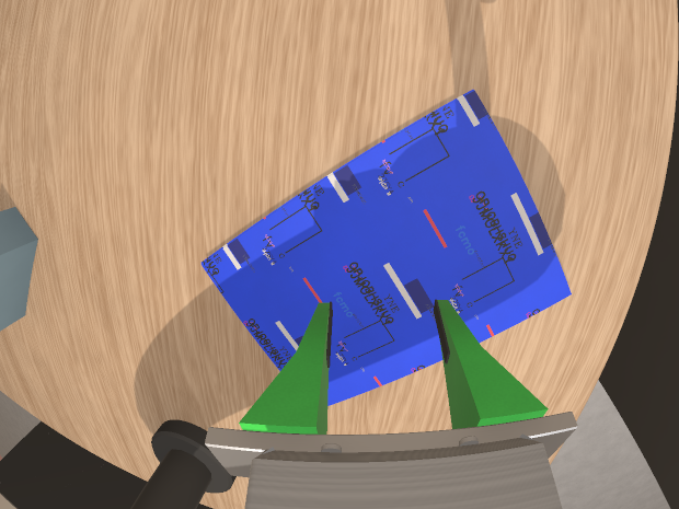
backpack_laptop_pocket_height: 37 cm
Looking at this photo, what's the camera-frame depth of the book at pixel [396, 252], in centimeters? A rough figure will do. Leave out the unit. 19
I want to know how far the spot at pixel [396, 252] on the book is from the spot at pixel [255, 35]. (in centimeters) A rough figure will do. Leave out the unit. 15
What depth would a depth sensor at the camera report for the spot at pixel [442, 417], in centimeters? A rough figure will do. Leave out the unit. 24
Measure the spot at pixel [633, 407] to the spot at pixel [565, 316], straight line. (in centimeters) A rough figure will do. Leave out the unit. 55
